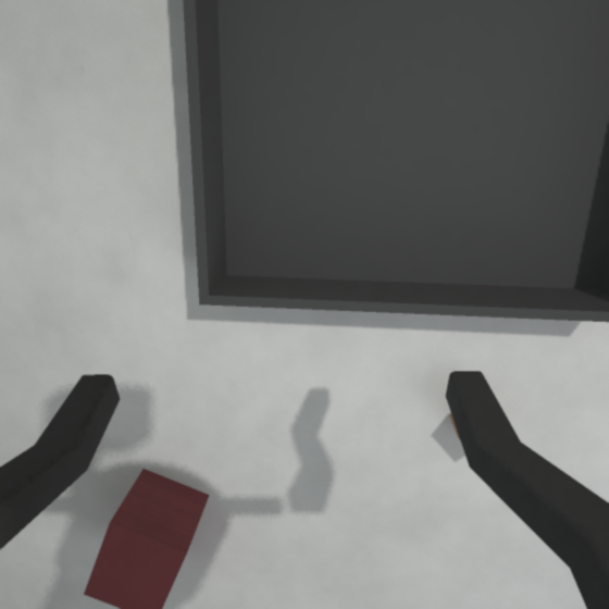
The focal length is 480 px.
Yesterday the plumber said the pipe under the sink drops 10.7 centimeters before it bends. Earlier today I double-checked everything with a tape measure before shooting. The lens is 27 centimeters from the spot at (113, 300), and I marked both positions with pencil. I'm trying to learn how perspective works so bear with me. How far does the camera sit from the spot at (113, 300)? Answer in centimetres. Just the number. 27
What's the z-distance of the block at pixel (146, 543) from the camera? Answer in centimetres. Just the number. 26.3
